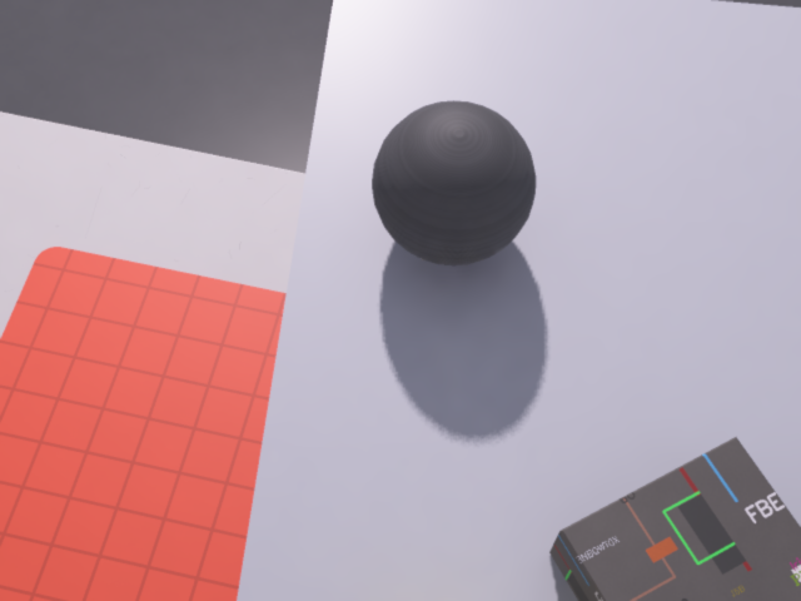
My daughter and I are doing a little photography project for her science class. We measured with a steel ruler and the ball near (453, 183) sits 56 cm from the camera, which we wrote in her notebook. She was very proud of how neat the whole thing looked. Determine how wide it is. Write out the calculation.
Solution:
Distance from the camera ≈ 56.0 cm (as stated)
Edges: (372, 182), (535, 182)
Size in the image = 535 − 372 = 163 px
Focal length ≈ 1130 px
Actual size = distance from the camera × size in the image ÷ focal length = 56.0 × 163 ÷ 1130 = 8.1 cm
